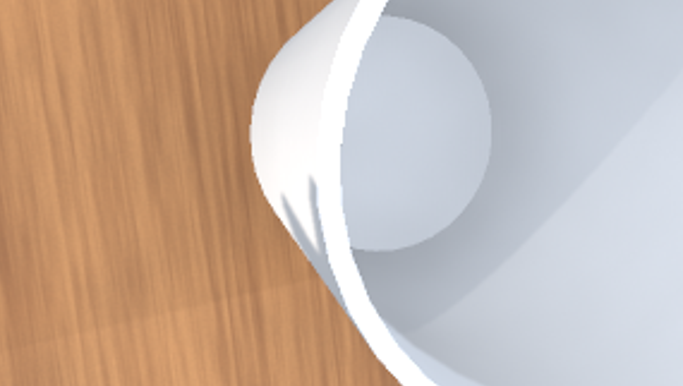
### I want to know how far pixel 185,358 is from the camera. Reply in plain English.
Roughly 25 centimetres.

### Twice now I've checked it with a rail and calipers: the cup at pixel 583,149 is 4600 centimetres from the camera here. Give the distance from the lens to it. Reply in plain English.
Roughly 22.7 centimetres. The 4600 centimetres figure must have the wrong number or unit.

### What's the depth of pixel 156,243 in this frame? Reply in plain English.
Roughly 24.6 centimetres from the viewpoint.

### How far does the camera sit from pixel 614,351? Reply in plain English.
The depth is 18.4 centimetres.

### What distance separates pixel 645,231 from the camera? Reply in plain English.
It's 20.3 centimetres away.

